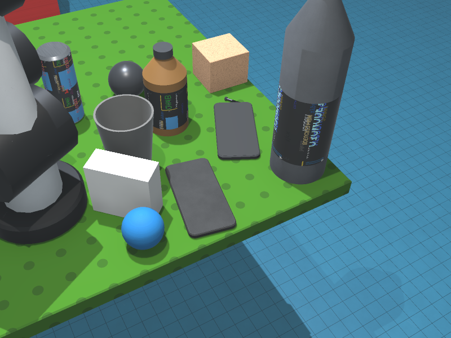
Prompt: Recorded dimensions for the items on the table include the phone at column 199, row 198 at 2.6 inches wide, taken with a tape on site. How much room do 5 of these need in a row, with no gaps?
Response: 13 inches

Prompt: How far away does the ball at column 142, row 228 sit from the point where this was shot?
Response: around 24.2 inches

